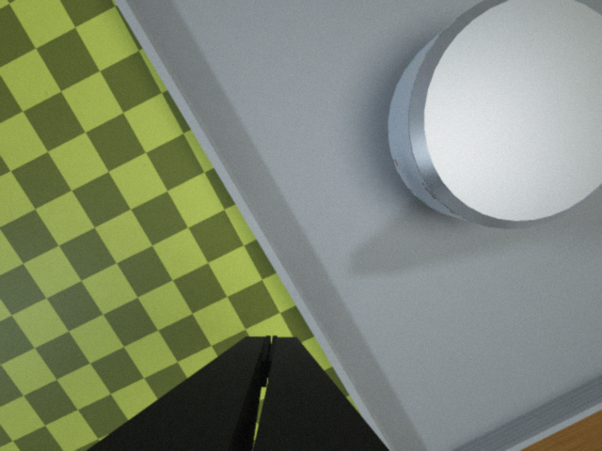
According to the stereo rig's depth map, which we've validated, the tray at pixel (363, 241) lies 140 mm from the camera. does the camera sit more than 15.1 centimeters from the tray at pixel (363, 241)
Nope.
